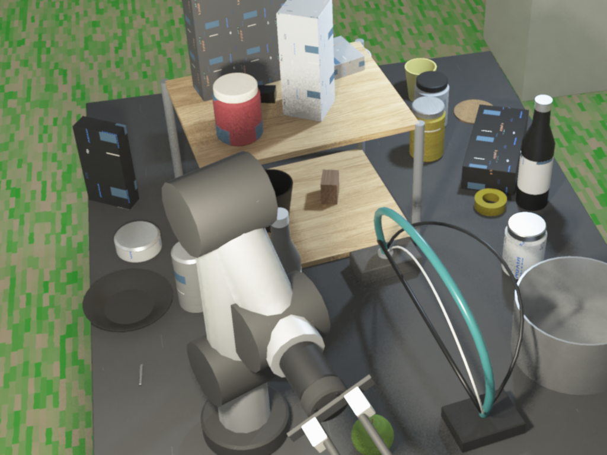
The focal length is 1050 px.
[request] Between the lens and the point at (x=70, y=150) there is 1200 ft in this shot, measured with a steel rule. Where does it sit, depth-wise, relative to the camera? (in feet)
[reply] That 1200 ft doesn't fit this picture. I'd estimate 12.3 ft.
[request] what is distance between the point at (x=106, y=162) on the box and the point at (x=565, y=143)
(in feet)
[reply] 6.9 ft.
